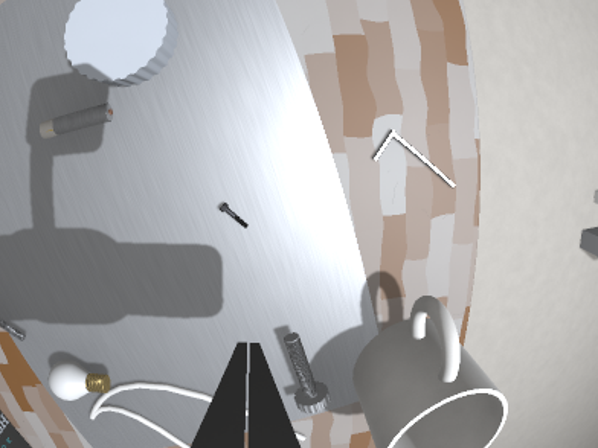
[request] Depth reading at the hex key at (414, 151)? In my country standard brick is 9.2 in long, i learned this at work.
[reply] 7.6 in.
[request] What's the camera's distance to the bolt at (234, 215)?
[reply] 7.5 in.
